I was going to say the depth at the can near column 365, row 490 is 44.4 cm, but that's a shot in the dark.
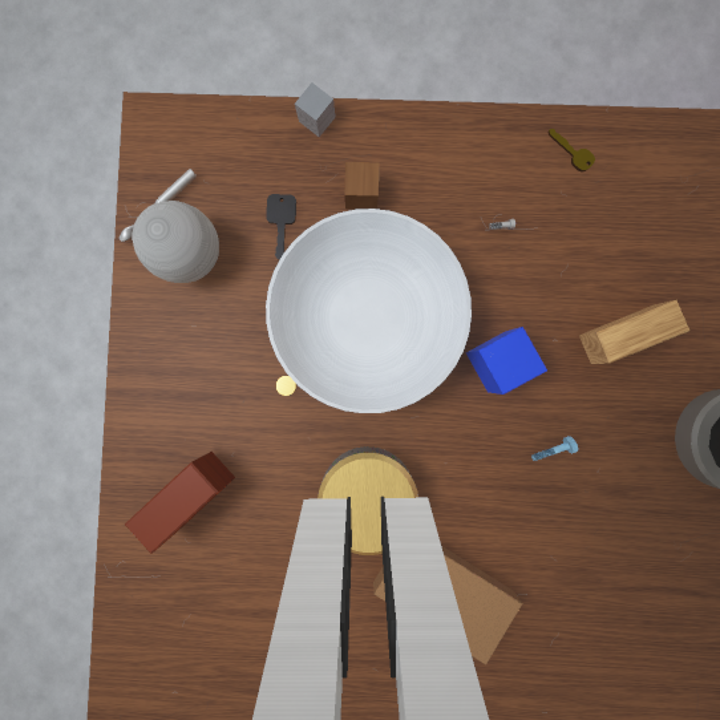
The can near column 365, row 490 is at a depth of 31.8 cm.
